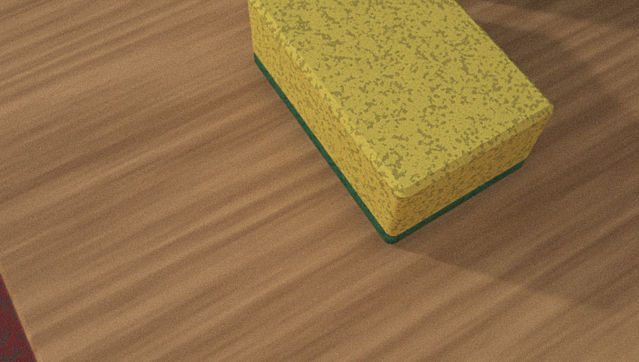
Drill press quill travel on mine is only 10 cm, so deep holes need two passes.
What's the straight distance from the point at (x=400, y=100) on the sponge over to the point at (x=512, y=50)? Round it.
roughly 8 cm

